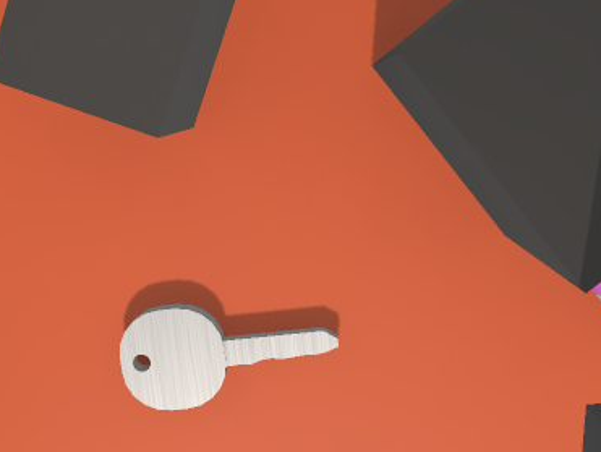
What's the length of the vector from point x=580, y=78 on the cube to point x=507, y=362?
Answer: It comes to 78 mm.
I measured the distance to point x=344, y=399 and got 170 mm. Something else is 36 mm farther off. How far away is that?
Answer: That comes to 206 mm.
